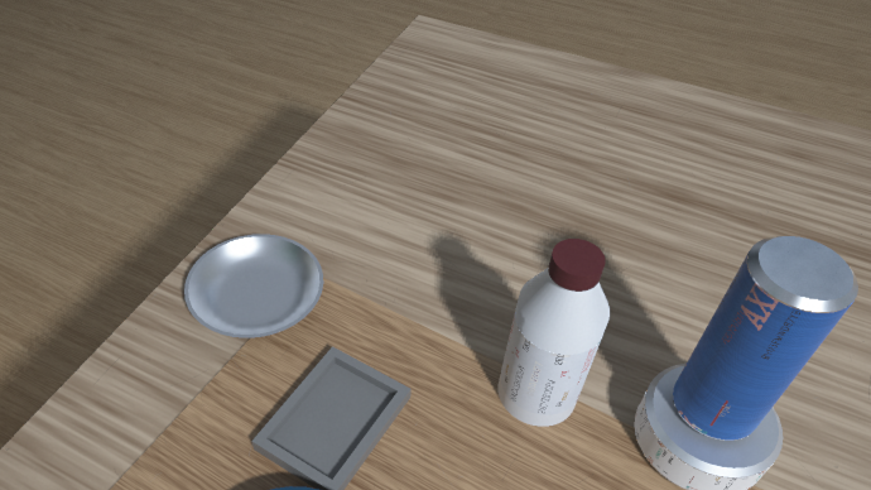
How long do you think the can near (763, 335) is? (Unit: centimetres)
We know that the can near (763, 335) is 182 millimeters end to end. 18.2 centimeters
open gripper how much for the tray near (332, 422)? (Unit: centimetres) 9.3 centimeters
